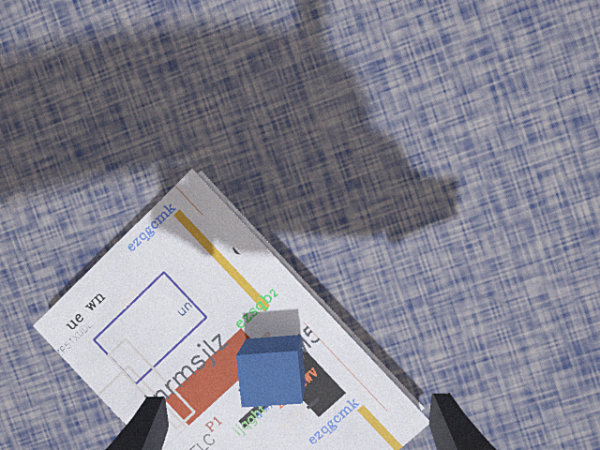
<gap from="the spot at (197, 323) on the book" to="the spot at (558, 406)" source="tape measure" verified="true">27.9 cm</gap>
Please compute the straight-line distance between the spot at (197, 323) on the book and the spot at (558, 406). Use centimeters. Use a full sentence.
As the crow flies, the spot at (197, 323) on the book to the spot at (558, 406) is 27.9 cm.
